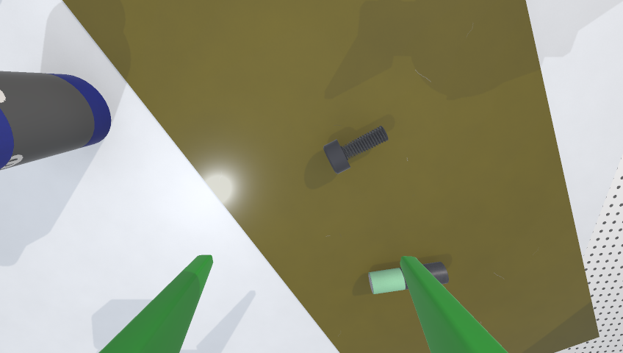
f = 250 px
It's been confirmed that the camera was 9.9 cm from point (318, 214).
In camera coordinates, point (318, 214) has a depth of 9.9 cm.
